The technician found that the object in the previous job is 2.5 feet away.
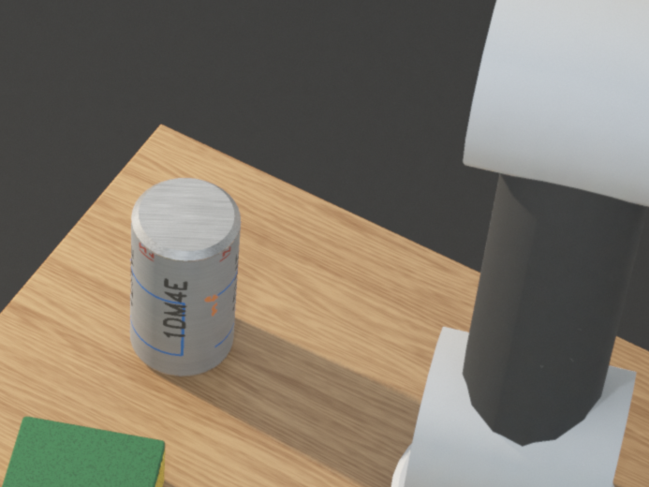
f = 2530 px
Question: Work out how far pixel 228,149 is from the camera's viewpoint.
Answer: ~9.1 feet

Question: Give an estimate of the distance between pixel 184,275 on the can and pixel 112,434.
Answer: ~0.3 feet

